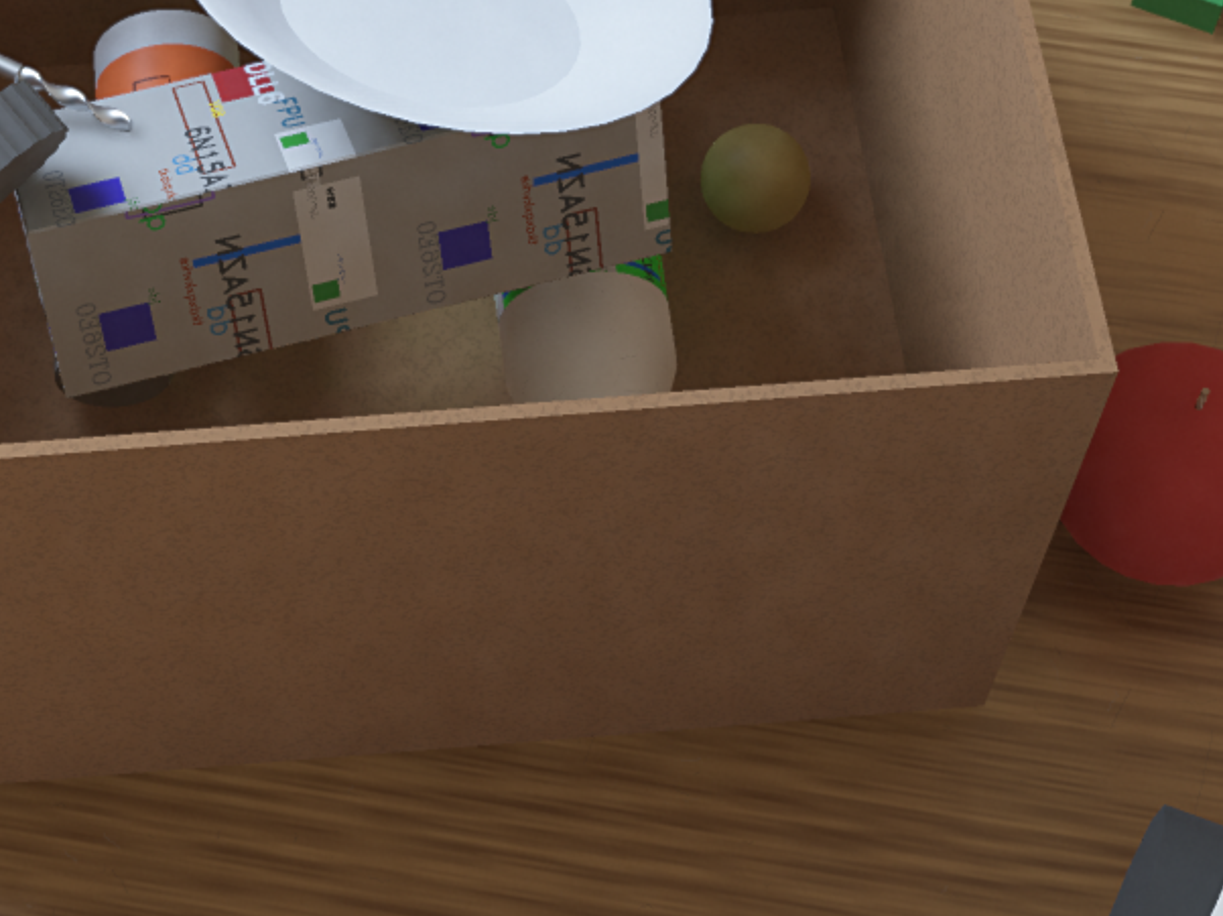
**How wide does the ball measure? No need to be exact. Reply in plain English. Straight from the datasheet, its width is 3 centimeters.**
It's 3 centimeters.

